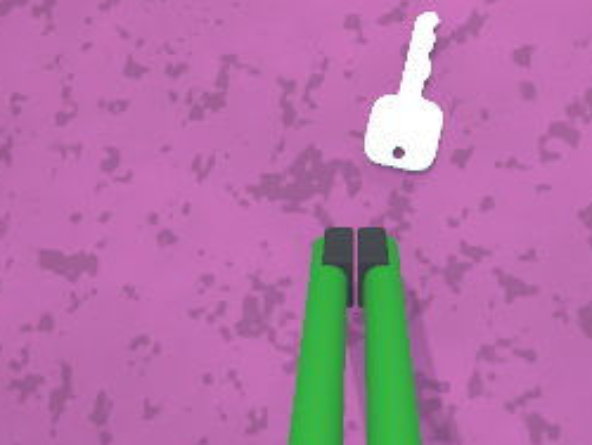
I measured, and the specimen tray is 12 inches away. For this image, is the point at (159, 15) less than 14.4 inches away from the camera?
yep

